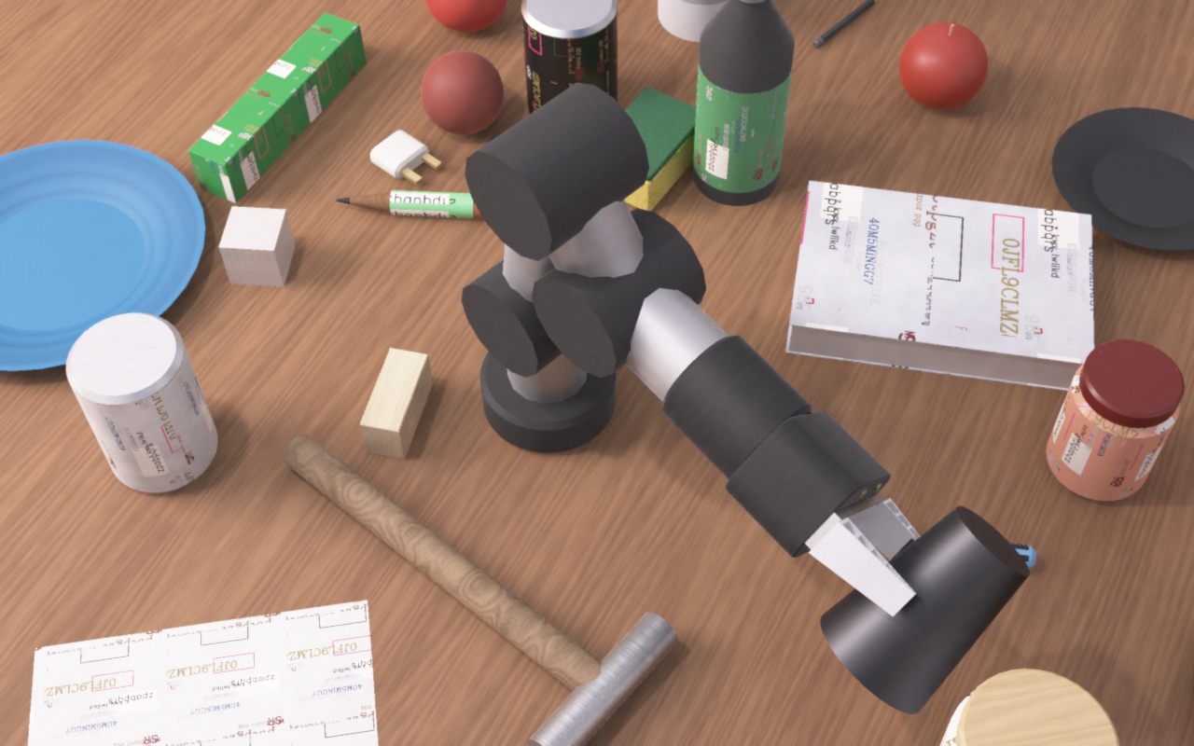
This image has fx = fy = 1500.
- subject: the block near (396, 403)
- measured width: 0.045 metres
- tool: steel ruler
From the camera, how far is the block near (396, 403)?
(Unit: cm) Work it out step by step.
True size = 4.5 cm (given)
Endpoints: (372, 393), (422, 412)
Size in the image = sqrt((422 - 372)^2 + (412 - 393)^2) = 53 px
Distance from the camera = focal length * true size / size in the image = 1500 * 4.5 / 53 = 127.4 cm
